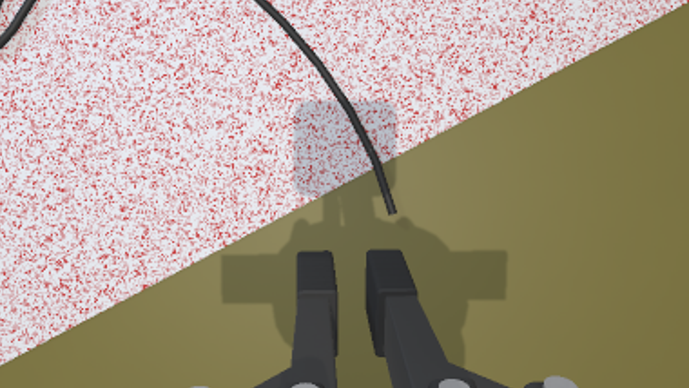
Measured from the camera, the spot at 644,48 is 36 cm away.
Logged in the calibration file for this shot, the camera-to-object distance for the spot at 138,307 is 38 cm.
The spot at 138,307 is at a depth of 38 cm.
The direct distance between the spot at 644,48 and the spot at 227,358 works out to 35 cm.
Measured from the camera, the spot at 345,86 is 38 cm away.
